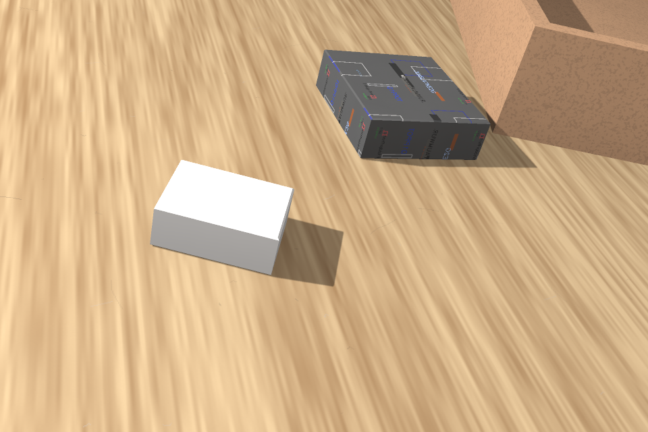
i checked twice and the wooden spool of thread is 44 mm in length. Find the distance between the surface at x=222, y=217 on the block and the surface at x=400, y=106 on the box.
156 mm.
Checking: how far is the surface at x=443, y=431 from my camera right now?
289 mm.
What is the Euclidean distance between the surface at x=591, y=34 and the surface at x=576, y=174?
86 mm.
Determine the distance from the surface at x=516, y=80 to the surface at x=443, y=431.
265 mm.
